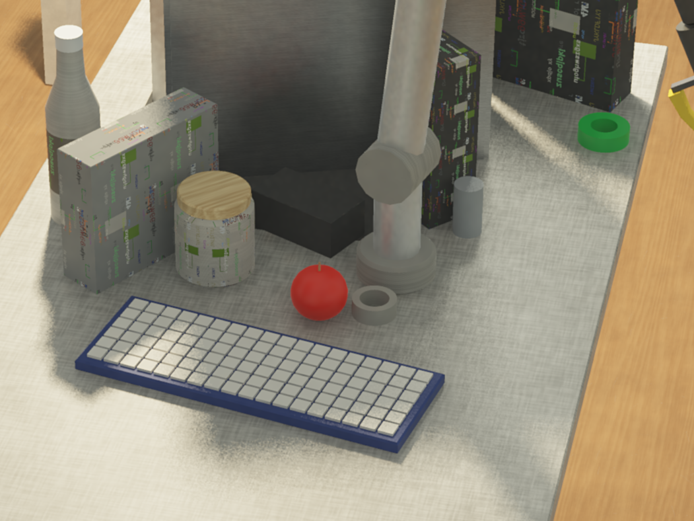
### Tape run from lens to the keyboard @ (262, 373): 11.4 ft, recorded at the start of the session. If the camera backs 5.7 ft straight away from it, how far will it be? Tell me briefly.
Going by the figure you gave, it's 17.1 ft.

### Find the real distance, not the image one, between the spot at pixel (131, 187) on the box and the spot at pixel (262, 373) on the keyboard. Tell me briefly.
1.1 ft

